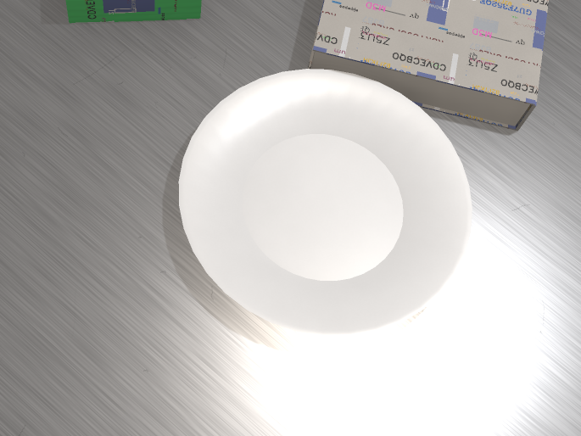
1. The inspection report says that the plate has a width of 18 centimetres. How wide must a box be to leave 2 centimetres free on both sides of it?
22 centimetres
